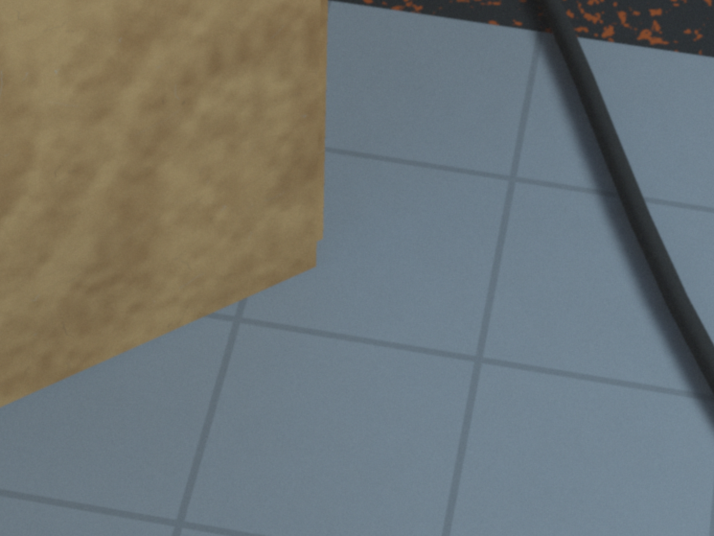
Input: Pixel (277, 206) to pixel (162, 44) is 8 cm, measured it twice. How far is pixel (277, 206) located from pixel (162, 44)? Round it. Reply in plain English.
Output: No need to estimate: it's 8 cm.
